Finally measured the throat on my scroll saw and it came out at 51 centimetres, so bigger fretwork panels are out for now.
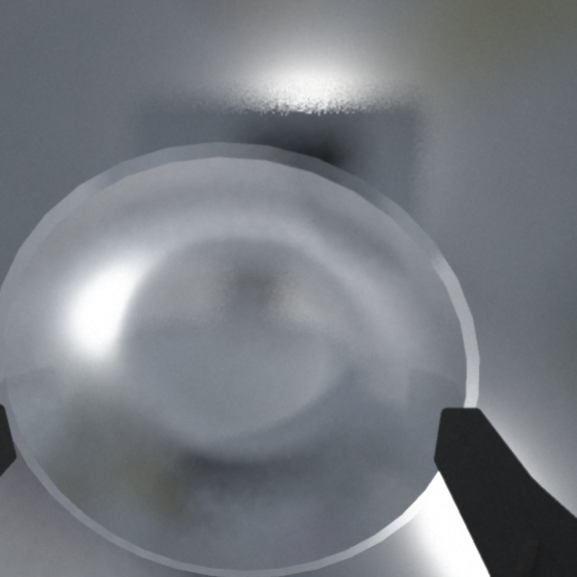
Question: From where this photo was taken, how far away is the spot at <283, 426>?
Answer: 13 centimetres

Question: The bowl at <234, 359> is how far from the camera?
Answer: 12.4 centimetres

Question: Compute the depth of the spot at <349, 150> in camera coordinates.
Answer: 10.9 centimetres

